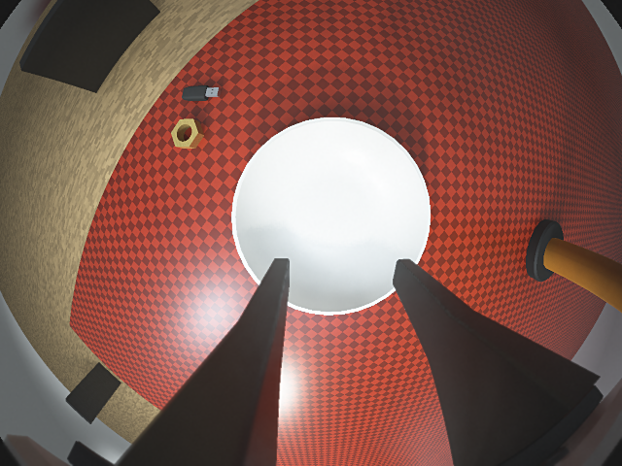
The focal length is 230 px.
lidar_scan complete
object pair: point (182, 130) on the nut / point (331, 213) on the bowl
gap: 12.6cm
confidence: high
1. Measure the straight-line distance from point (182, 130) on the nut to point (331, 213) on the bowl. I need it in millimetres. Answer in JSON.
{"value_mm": 126}
